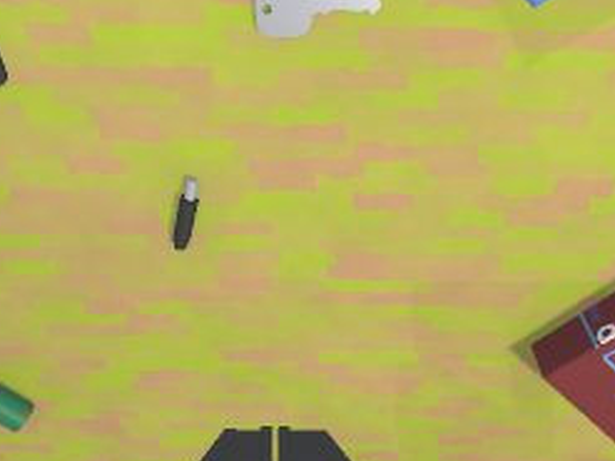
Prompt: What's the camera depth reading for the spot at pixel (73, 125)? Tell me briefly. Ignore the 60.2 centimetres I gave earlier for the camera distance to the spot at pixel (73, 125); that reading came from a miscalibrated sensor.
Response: Depth: 33.6 centimetres.

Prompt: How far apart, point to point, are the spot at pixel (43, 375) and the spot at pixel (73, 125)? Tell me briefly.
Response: 17 centimetres

